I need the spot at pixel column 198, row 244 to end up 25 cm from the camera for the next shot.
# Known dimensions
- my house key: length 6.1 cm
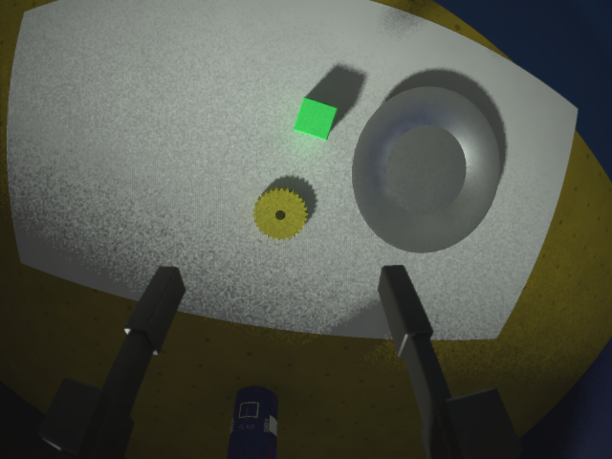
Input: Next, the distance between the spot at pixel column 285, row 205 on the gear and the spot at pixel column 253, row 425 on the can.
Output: 23.2 cm
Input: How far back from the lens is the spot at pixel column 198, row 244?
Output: 24.1 cm
